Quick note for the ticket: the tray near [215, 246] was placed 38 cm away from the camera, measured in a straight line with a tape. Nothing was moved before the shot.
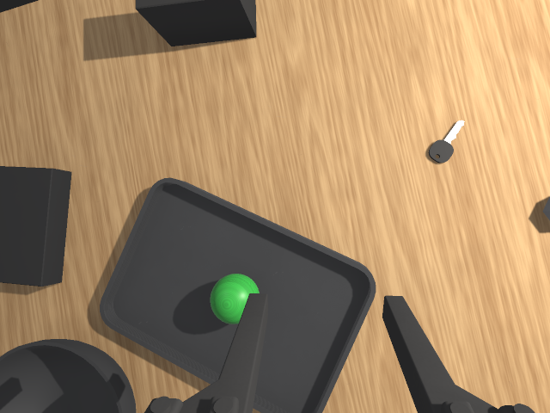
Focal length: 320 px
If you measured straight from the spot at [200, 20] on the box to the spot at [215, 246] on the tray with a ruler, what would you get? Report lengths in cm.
24.9 cm

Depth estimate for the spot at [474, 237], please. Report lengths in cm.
32.7 cm

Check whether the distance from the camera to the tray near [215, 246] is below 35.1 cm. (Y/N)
N

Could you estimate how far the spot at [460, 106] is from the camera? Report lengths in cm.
33.6 cm

